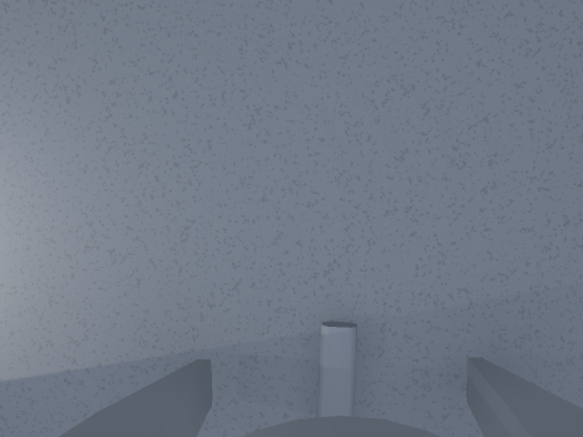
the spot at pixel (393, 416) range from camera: 16.1 cm
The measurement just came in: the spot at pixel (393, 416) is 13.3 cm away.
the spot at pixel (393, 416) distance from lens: 13.3 cm
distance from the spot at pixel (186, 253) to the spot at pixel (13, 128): 5.8 cm
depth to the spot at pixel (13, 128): 14.1 cm
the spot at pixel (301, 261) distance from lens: 13.4 cm
